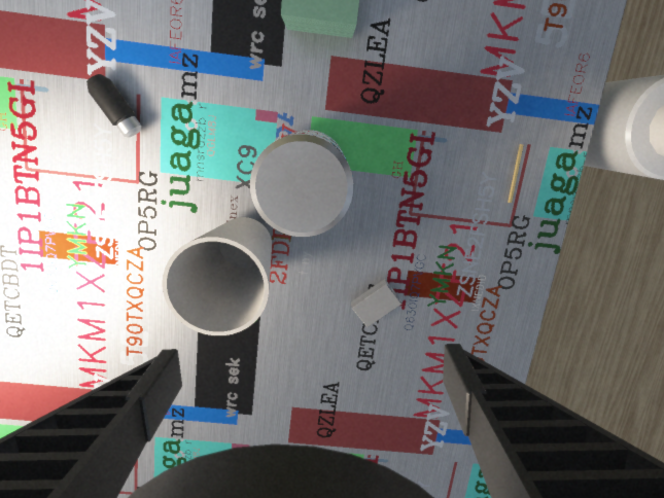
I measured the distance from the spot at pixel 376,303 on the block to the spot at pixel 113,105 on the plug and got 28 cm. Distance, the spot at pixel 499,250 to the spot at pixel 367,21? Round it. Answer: about 24 cm
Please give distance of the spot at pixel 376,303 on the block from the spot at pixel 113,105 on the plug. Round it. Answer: 28 cm
